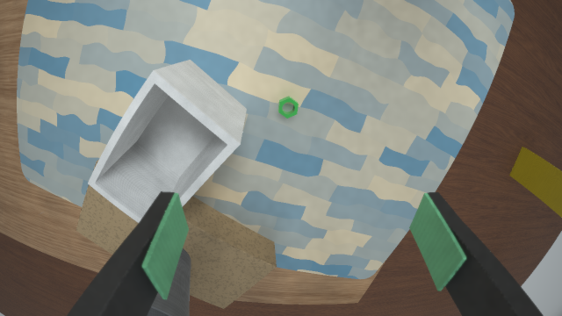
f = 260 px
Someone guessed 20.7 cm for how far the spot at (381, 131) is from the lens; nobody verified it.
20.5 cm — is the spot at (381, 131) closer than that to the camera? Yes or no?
no
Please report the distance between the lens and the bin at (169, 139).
Along the camera's viewing axis, the bin at (169, 139) is 22.6 cm out.
